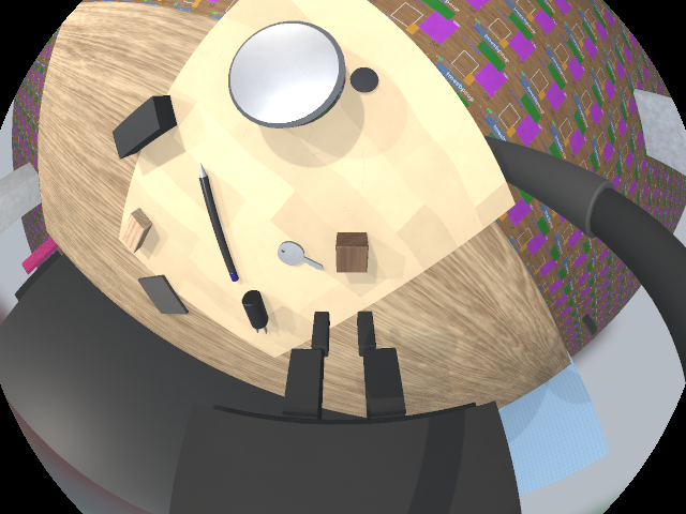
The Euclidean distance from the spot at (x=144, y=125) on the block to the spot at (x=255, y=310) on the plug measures 23.7 cm.
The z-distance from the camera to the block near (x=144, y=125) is 12.8 cm.
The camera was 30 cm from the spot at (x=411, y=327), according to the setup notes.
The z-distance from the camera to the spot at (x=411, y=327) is 30 cm.
